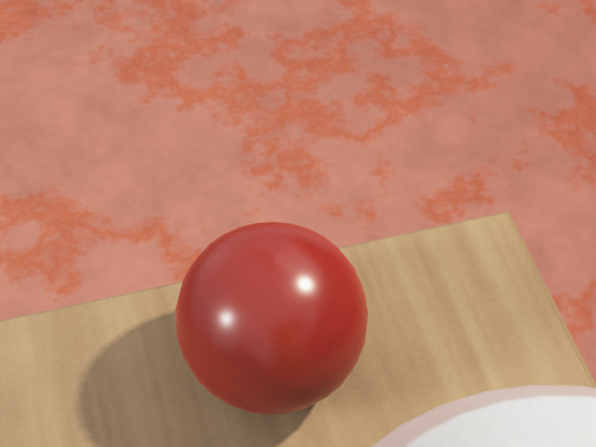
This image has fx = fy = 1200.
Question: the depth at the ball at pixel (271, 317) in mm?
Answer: 247mm

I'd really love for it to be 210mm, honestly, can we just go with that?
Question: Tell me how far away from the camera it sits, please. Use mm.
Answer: 247mm

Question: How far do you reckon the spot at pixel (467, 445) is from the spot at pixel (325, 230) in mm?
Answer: 1187mm

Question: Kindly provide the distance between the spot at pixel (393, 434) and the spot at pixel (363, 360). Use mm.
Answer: 148mm

